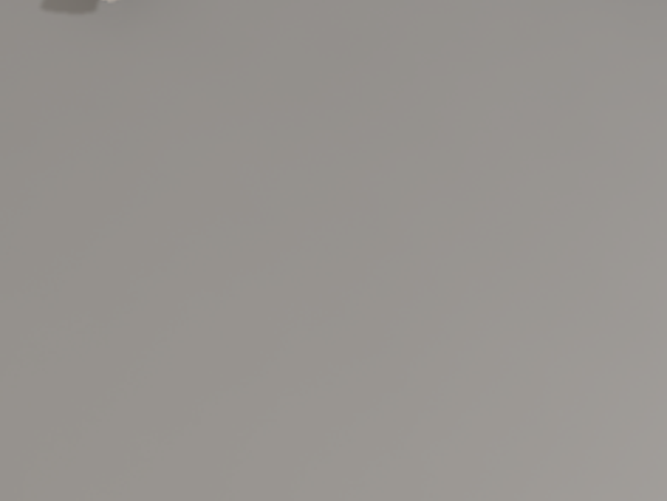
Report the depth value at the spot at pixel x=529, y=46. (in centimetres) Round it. 32
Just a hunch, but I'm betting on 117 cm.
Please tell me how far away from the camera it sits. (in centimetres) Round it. 32
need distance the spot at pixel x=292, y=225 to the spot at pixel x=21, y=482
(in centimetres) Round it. 8
